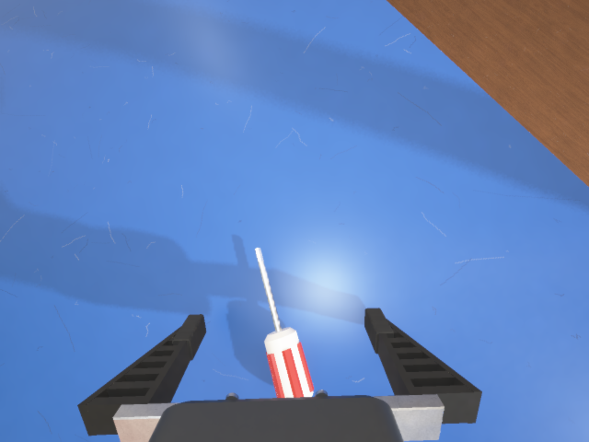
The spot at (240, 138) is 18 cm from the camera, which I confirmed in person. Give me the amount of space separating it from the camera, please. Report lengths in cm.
Using the given value, 18 cm.
